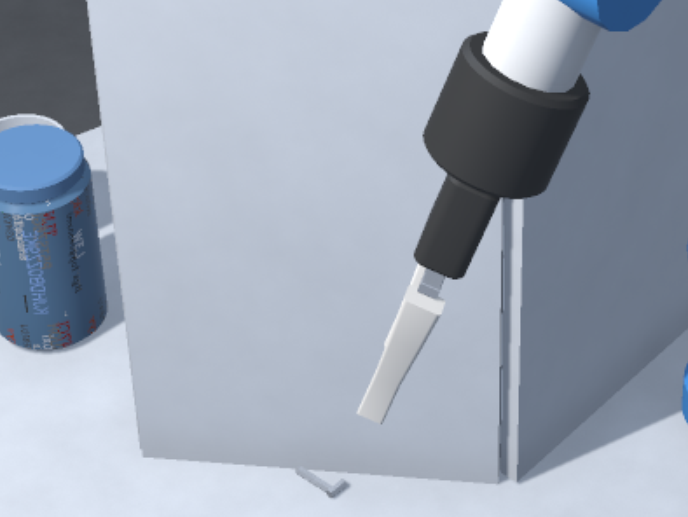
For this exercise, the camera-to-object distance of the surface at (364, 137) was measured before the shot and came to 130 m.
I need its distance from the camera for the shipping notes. It looks closer to 133.1 cm, so I'd double-check that 130 m.
